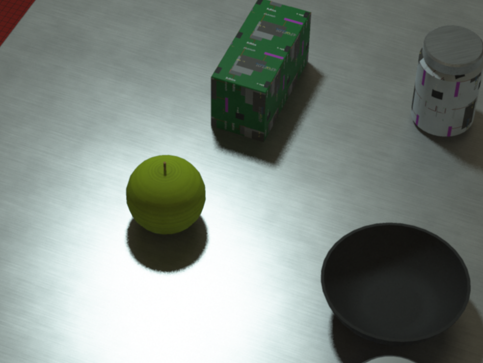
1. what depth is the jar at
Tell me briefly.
The distance from the camera to the jar is 146 centimeters.
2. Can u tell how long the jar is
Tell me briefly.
The overall length of the jar works out to 12 centimeters.
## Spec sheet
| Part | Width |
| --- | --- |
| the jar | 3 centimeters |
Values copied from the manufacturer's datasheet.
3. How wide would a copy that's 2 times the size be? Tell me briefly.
That would be 6 centimeters.
